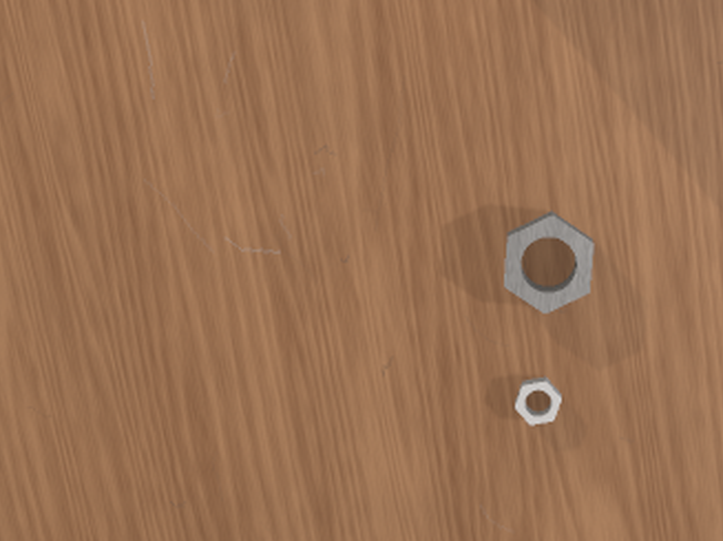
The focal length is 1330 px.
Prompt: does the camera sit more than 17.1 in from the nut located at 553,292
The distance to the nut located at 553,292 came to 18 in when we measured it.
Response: yes

